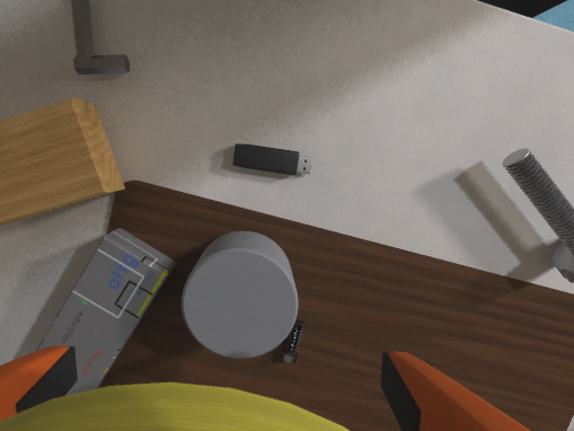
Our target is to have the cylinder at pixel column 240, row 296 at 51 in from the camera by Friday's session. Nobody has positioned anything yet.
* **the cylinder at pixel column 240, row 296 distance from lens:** 6 in
